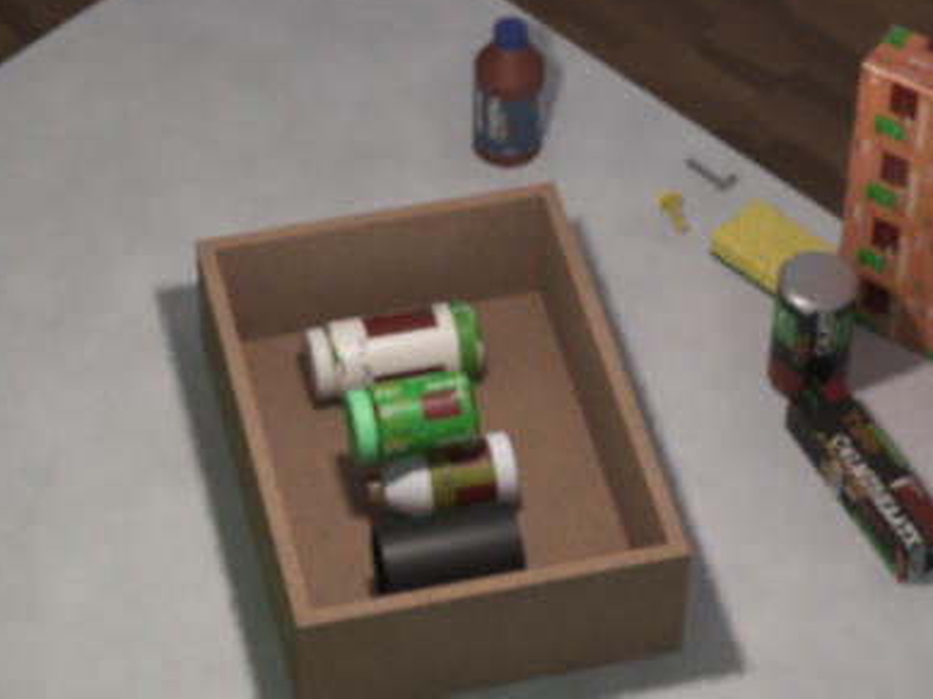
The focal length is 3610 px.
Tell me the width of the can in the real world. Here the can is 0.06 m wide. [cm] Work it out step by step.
Real size = 6.0 cm (your figure)
Answer: 6.0 cm
